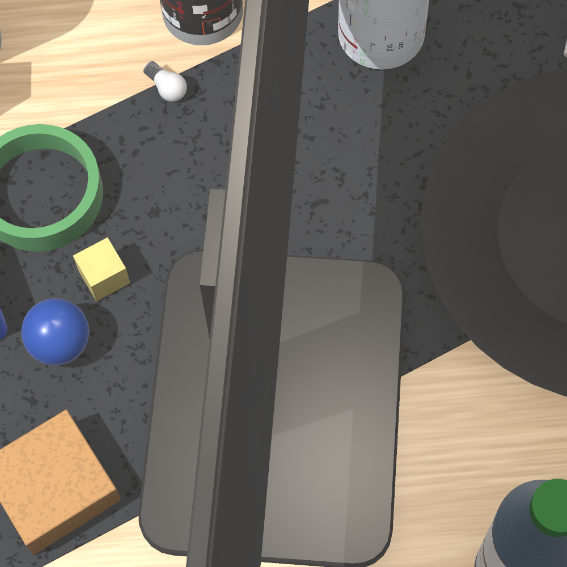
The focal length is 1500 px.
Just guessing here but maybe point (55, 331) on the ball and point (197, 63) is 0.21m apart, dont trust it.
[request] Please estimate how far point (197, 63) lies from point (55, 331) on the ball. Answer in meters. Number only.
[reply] 0.26
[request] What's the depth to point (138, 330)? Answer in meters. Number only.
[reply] 1.06
